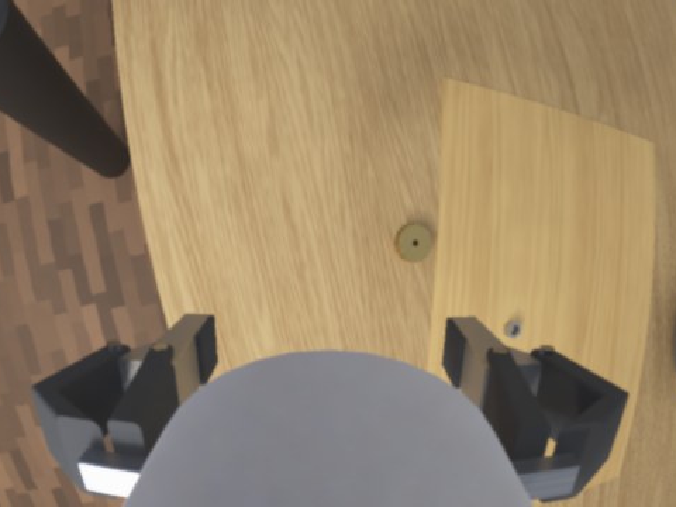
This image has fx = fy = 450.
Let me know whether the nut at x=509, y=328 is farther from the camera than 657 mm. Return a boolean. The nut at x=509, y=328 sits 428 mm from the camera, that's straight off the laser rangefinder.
false

